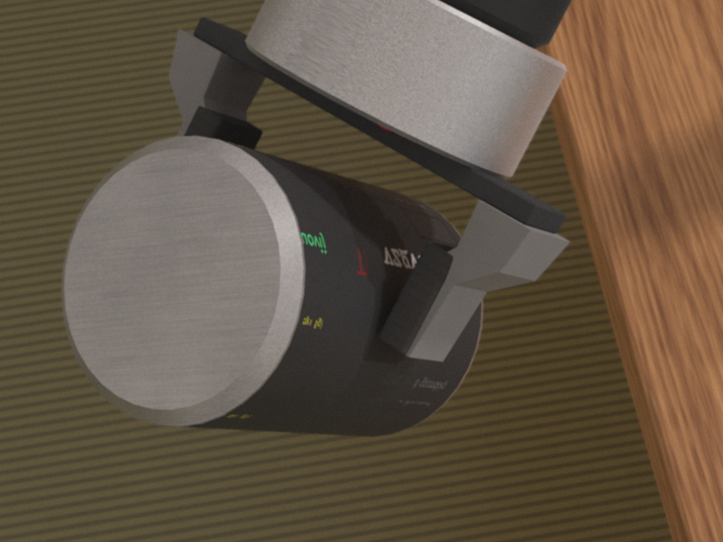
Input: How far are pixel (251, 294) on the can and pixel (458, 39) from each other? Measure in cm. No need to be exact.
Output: That's roughly 8 centimeters.
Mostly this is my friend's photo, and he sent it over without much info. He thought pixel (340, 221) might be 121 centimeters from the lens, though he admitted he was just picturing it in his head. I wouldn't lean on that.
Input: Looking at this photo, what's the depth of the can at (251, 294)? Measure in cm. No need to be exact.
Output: Depth: 46 centimeters.
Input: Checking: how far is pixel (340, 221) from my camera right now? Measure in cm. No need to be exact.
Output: Roughly 48 centimeters from the viewpoint.
